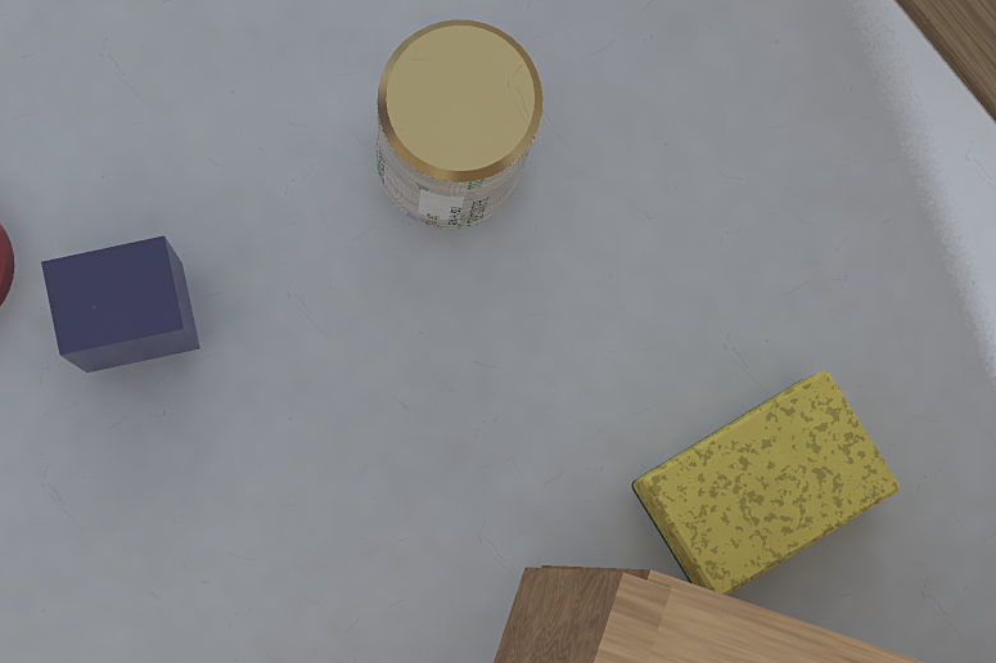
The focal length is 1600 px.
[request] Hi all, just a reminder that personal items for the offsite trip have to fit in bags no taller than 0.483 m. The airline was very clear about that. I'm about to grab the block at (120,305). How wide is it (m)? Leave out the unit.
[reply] 0.064
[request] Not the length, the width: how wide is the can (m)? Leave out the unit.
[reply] 0.072
